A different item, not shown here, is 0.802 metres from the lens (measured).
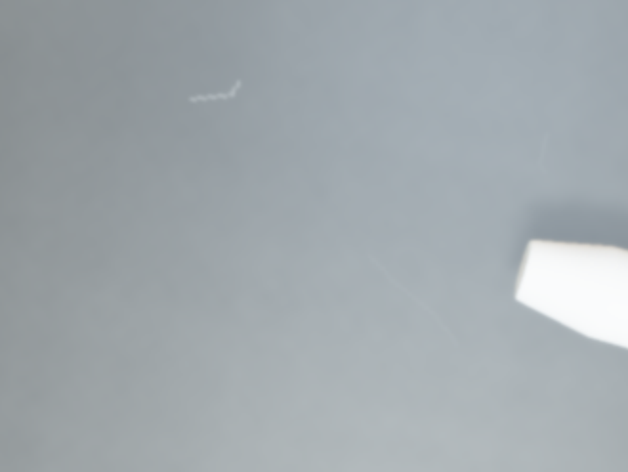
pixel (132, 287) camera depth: 0.116 metres
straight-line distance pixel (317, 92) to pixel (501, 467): 0.038 metres
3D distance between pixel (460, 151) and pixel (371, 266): 0.013 metres
